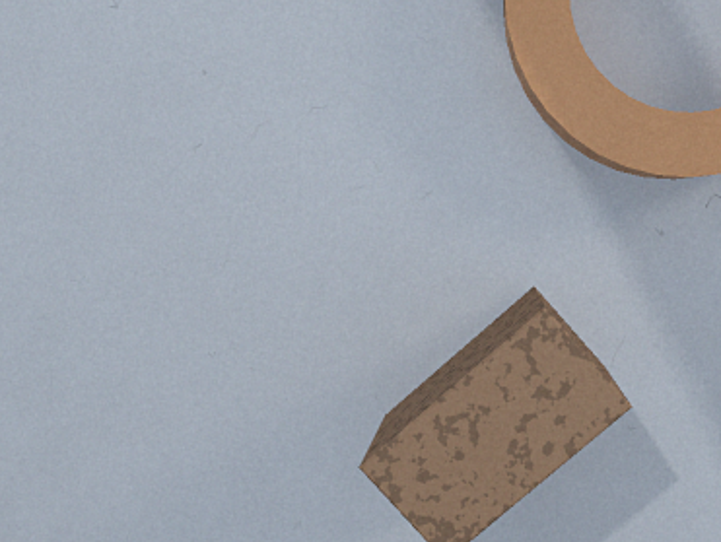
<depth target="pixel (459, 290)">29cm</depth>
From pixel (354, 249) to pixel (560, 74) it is 9.3cm.
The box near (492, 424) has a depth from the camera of 23cm.
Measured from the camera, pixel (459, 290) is 29cm away.
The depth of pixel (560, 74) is 25.5cm.
